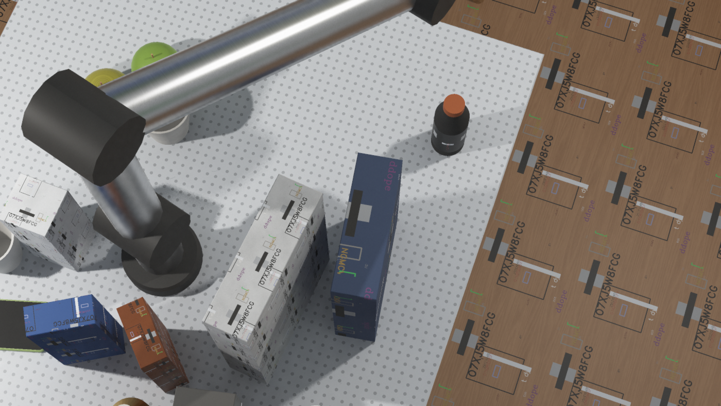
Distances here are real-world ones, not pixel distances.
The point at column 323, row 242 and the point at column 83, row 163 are 471mm apart.
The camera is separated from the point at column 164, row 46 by 1732mm.
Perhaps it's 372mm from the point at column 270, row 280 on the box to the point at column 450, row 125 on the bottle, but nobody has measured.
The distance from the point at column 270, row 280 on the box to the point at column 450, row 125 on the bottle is 408mm.
